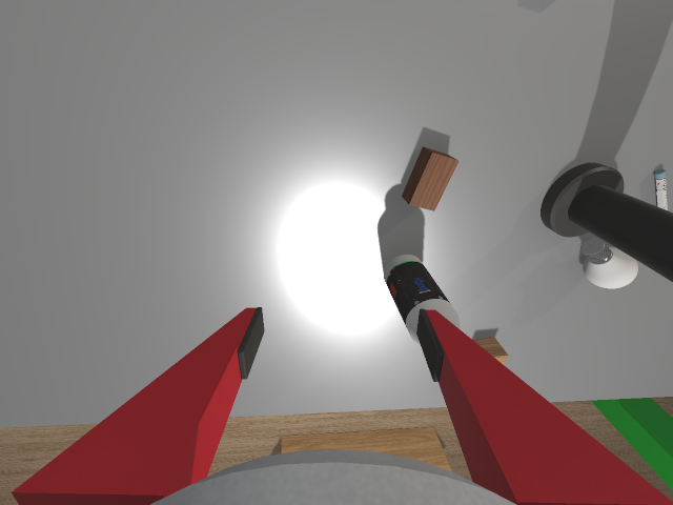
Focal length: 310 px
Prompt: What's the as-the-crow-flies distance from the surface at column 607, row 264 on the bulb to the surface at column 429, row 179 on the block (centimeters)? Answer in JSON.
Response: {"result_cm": 27.7}

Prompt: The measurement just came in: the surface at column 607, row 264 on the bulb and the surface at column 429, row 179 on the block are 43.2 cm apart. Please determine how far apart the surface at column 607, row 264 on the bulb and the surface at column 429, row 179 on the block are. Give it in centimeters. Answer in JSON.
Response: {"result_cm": 43.2}

